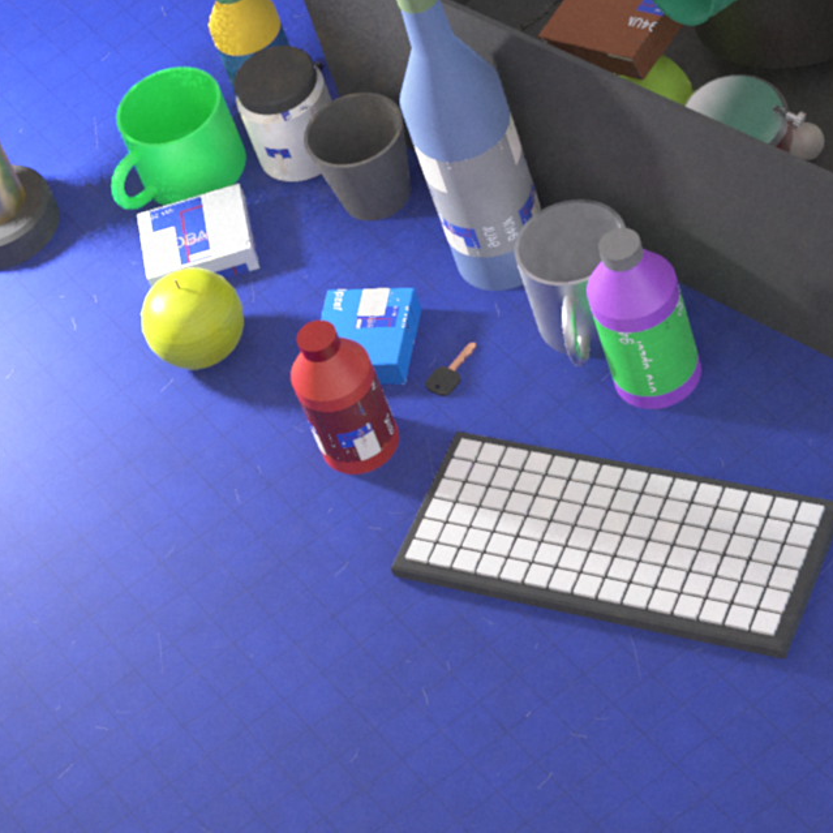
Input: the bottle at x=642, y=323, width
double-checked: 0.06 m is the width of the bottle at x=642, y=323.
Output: 0.06 m.
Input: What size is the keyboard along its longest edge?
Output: 0.28 m.
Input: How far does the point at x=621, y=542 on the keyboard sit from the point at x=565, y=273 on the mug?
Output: 0.25 m.
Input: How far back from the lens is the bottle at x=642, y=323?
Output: 2.15 m.
